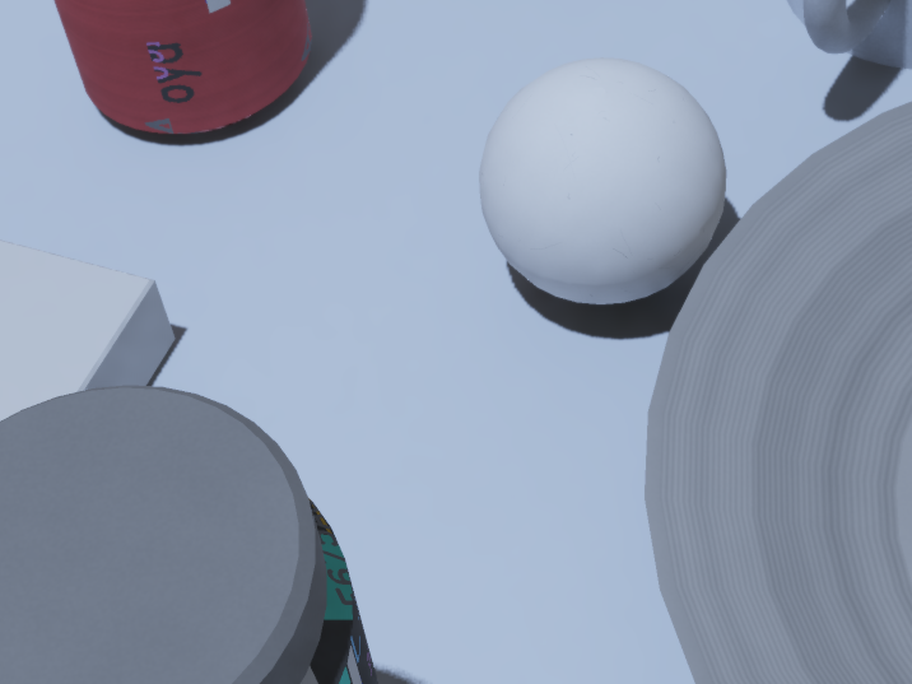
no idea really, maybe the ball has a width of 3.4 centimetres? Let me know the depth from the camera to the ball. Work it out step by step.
Actual span ~ 5.5 cm
Edge pixels: (479, 180), (725, 180)
Apparent span = 725 - 479 = 246 px
Focal length ~ 1700 px
Depth = focal length * actual span / apparent span = 1700 * 5.5 / 246 = 38.0 cm
